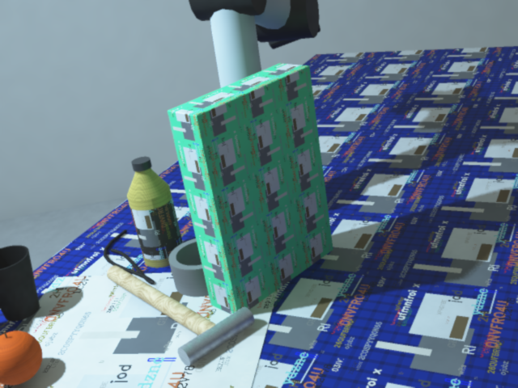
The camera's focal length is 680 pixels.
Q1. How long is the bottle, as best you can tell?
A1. 18.5 centimeters.

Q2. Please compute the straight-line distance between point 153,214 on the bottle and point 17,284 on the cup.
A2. 22.7 centimeters.

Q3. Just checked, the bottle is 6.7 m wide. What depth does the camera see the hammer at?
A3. 93.6 centimeters.

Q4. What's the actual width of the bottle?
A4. 6.7 m can't be right. It looks like about 6.7 centimeters.

